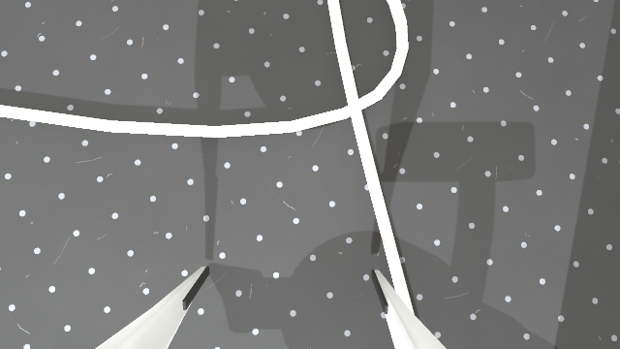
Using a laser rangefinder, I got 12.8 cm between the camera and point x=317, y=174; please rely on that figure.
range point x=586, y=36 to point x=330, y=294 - 19.4 cm
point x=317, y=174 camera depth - 12.8 cm
